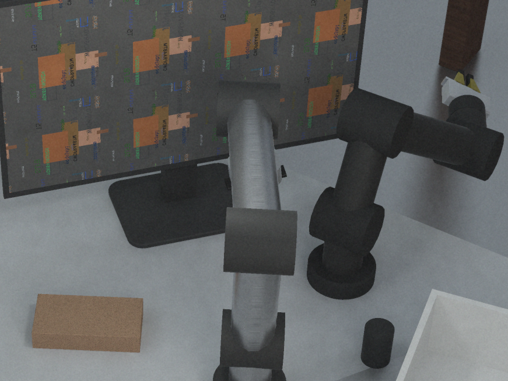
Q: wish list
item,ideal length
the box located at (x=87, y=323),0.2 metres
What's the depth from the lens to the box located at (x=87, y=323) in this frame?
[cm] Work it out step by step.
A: True span ~ 16.4 cm
Opposite edges: (34, 320), (141, 325)
Apparent span = sqrt((141 - 34)**2 + (325 - 320)**2) = 107 px
Focal length ~ 1560 px
Distance = focal length * true span / apparent span = 1560 * 16.4 / 107 = 239.1 cm
